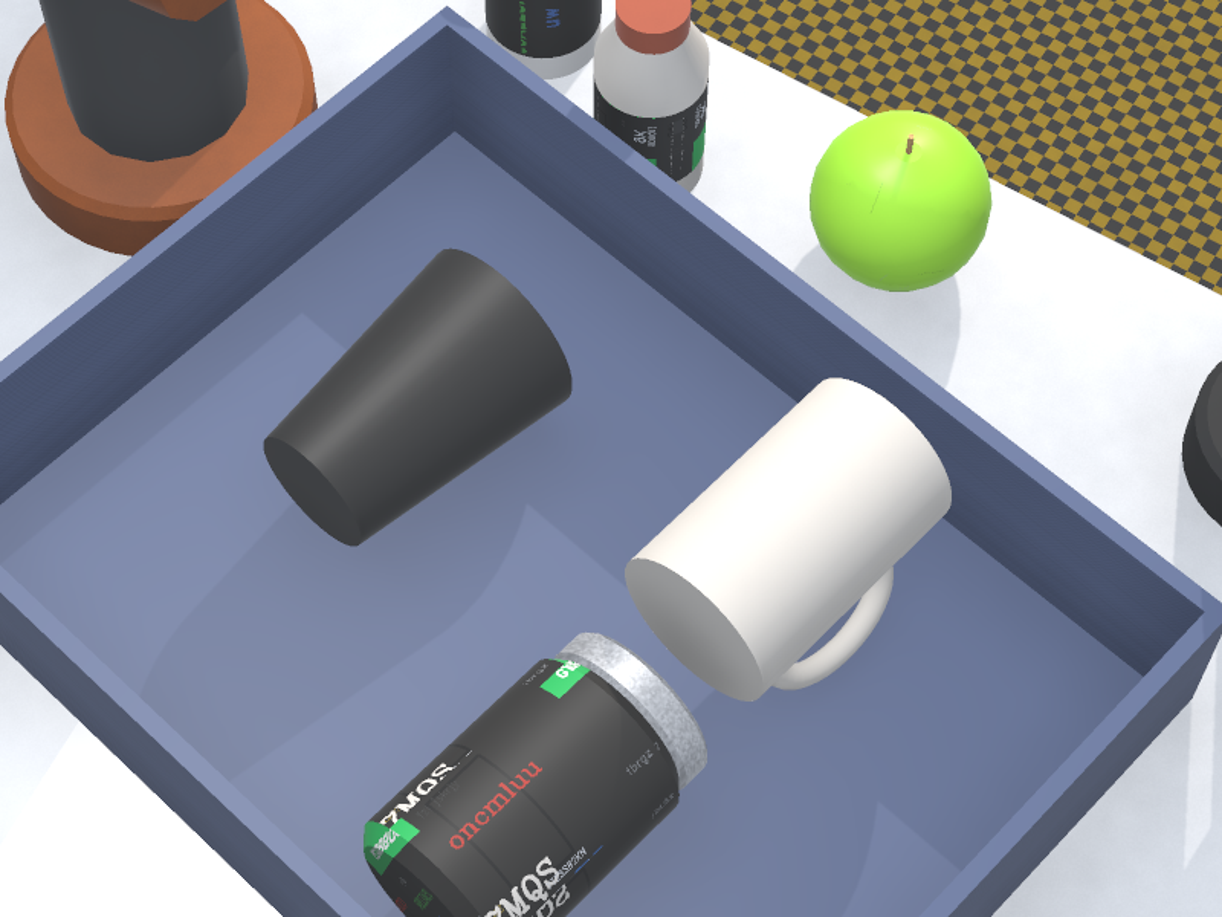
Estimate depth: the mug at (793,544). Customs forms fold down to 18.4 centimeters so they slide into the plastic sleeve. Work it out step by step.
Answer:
True span: about 12.1 cm
Edges: (682, 662), (923, 437)
Apparent span = sqrt((923 - 682)^2 + (662 - 437)^2) = 330 px
Focal length: about 2690 px
Depth = focal length * true span / apparent span = 2690 * 12.1 / 330 = 98.6 cm
